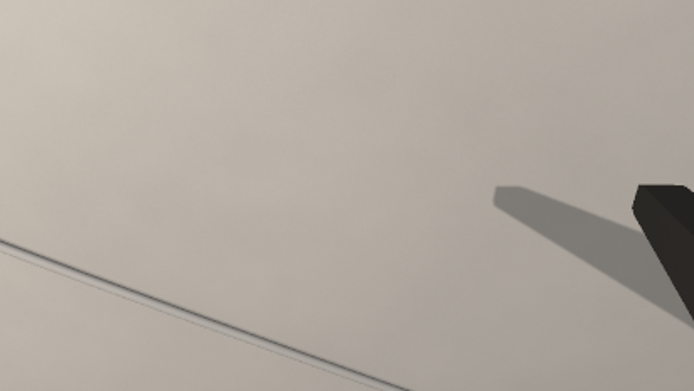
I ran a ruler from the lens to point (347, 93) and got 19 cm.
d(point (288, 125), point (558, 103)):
7.1 cm
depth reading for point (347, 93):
19 cm
